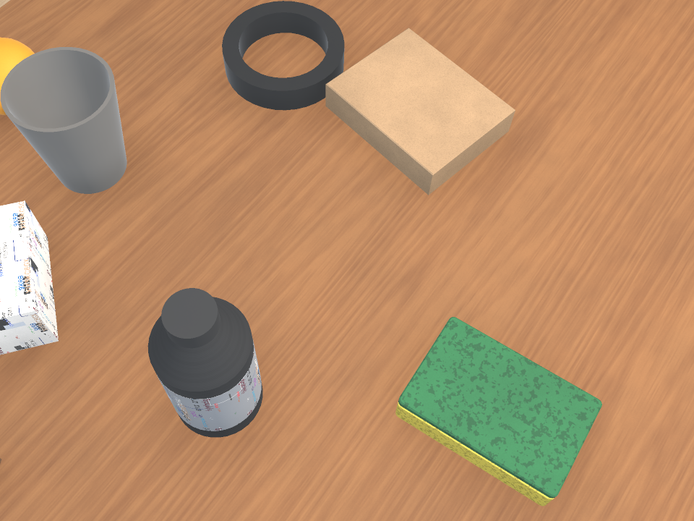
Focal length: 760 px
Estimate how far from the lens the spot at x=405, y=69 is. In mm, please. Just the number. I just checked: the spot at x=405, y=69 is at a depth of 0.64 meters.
640
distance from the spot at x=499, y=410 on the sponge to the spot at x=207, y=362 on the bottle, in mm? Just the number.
195
